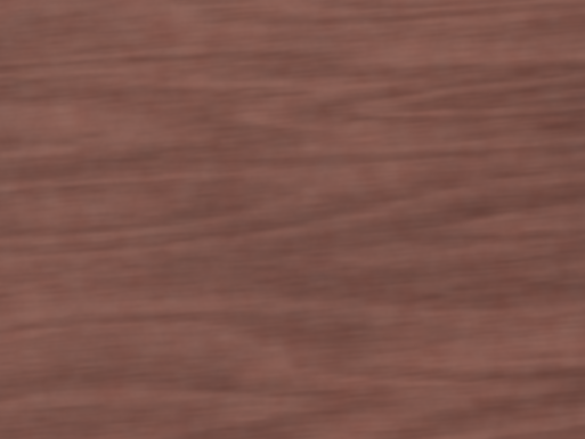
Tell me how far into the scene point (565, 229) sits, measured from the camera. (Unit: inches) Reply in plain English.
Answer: The depth is 33.8 in.
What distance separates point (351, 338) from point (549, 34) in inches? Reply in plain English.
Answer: I get 3.4 in.
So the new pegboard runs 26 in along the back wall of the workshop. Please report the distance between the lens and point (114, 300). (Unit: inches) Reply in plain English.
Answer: I'd say 34.3 in.
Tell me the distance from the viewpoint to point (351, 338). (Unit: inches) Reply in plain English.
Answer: Depth: 34.1 in.
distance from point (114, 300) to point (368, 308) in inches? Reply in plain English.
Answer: Close to 2.4 in.
